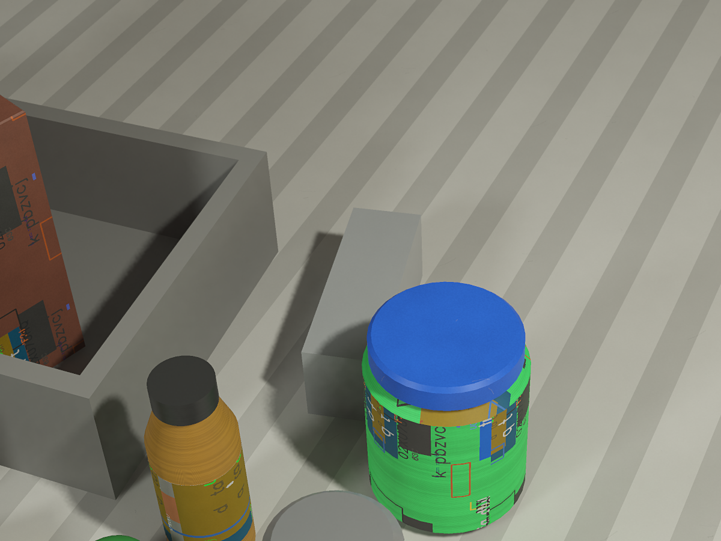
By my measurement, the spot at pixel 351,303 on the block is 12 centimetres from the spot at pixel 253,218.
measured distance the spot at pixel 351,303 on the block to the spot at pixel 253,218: 12 centimetres
